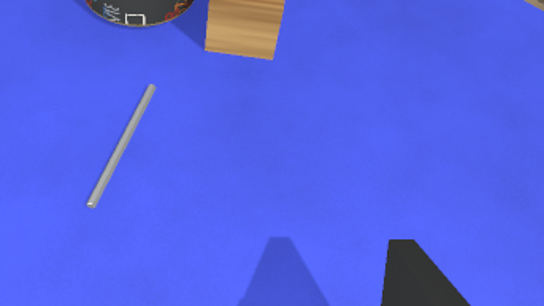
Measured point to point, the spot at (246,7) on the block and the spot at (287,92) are 39 millimeters apart.
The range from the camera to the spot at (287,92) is 242 millimeters.
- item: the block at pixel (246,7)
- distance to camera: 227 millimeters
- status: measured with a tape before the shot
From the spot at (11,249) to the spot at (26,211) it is 14 millimeters.
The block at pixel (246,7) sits 227 millimeters from the camera.
